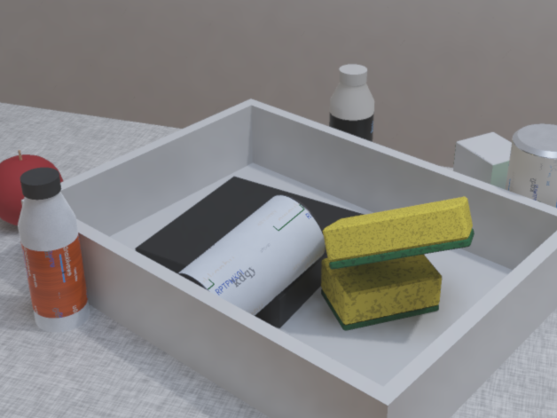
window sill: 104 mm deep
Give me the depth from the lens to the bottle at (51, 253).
About 699 mm

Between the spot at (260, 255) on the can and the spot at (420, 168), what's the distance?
About 217 mm

